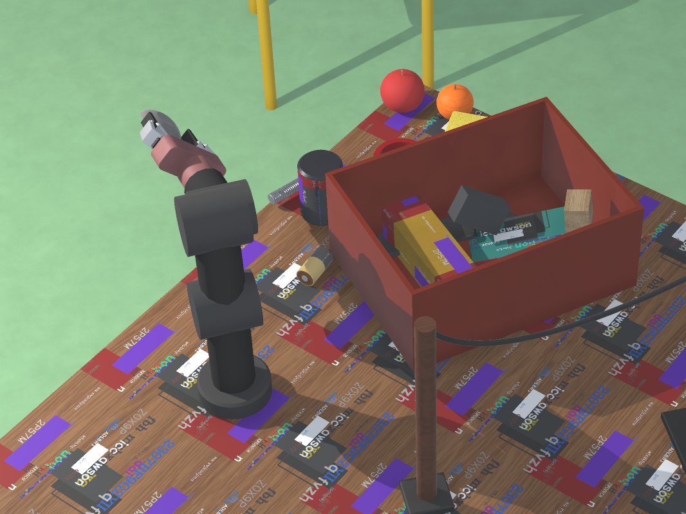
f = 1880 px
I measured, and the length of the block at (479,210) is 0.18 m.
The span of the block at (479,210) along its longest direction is 0.18 m.
